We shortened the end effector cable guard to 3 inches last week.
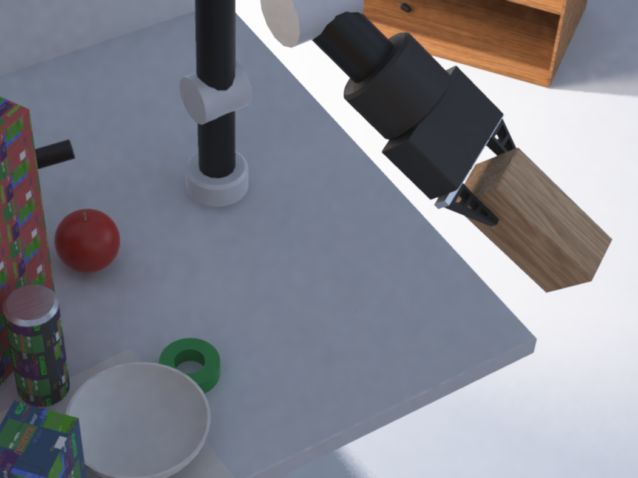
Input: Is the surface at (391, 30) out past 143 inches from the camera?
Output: no
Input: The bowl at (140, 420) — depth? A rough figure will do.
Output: approx. 56 inches
